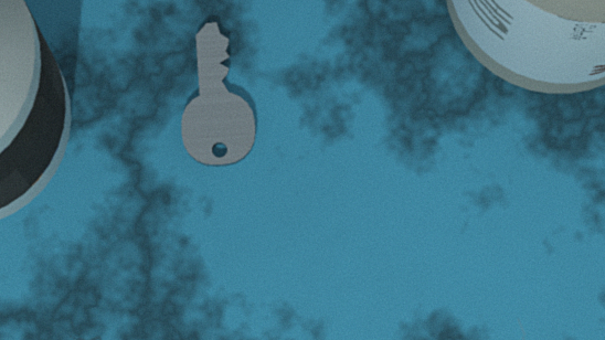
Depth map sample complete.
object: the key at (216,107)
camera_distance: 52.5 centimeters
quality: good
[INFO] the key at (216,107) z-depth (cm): 52.5
